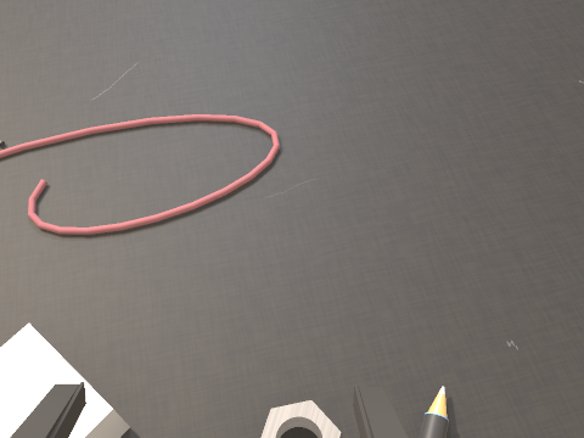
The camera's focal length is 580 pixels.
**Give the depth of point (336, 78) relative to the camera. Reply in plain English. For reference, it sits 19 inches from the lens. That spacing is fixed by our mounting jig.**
That's 19 inches.

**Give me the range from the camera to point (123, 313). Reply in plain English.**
Depth: 14 inches.

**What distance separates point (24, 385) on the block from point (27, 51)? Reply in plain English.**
13 inches

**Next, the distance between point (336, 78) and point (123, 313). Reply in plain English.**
It comes to 10 inches.

